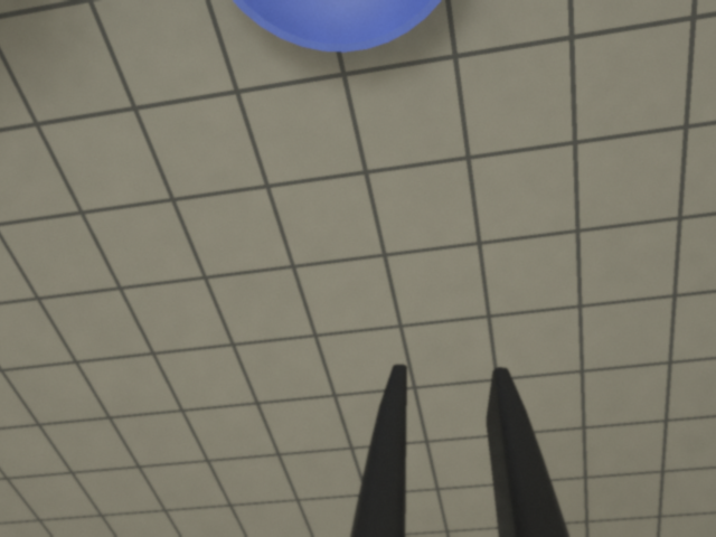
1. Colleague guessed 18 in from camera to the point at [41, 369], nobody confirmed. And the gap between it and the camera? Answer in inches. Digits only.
16.3
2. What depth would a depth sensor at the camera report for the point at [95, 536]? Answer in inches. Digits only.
20.1
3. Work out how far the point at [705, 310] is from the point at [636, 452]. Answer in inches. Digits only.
4.4
